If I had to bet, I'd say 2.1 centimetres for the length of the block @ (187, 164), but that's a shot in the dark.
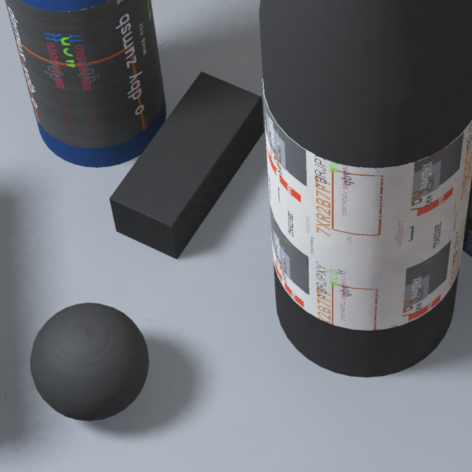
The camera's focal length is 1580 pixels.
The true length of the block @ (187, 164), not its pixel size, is 8.3 centimetres.
